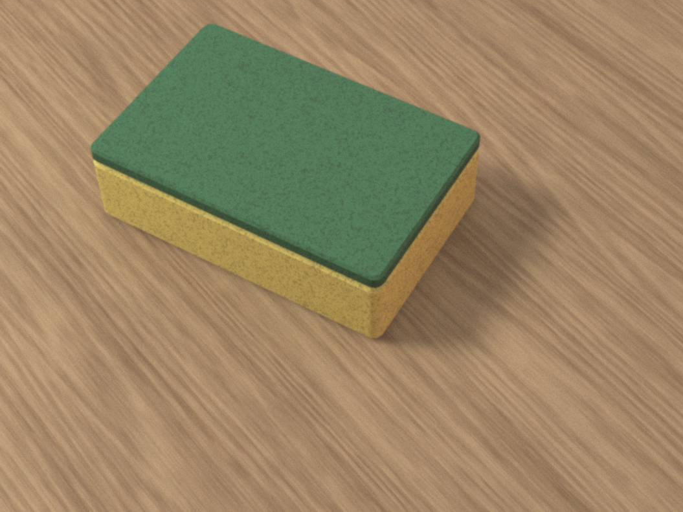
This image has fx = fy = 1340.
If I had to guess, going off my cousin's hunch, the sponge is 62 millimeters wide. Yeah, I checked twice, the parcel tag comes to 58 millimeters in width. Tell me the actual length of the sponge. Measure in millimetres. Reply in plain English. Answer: Looks like 119 mm.
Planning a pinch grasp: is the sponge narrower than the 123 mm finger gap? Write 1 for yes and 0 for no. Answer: 1
